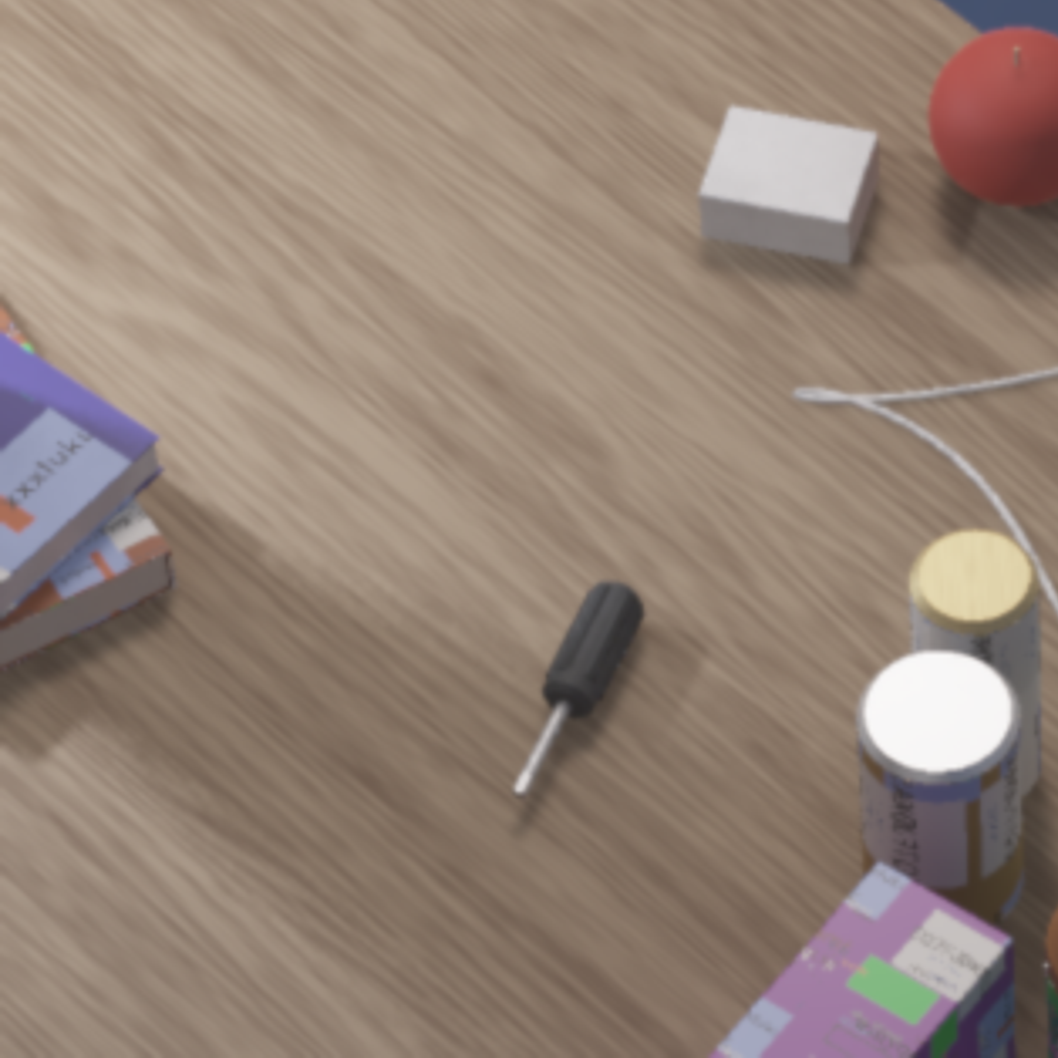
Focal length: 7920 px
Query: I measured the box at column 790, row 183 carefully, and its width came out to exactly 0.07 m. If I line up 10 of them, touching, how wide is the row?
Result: Going by the figure you gave, it's 0.7 m.
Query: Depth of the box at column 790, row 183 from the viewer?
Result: 3.34 m.
